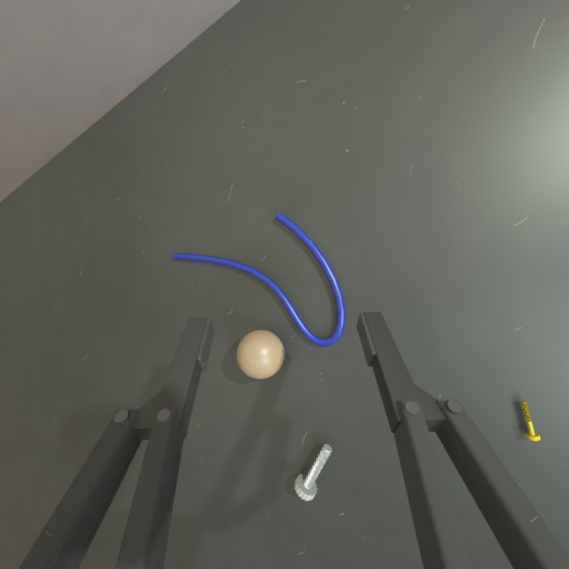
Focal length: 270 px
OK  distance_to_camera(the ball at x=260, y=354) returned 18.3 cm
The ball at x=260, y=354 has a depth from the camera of 18.3 cm.
